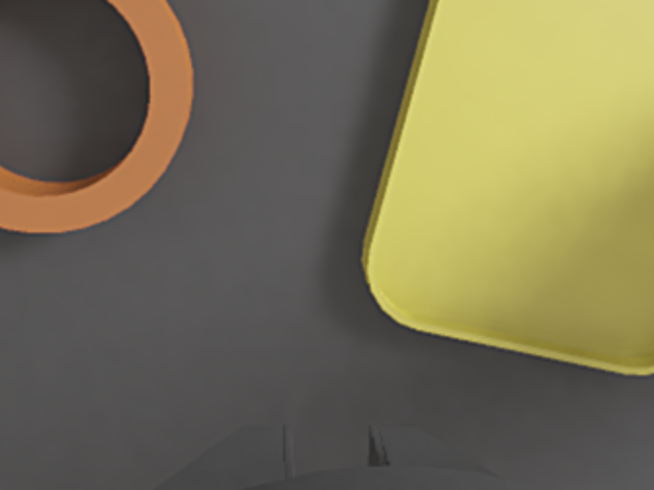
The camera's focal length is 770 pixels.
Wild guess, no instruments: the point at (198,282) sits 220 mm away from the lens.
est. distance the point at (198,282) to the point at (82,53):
97 mm
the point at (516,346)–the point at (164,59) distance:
174 mm
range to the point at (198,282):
303 mm
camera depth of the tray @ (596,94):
297 mm
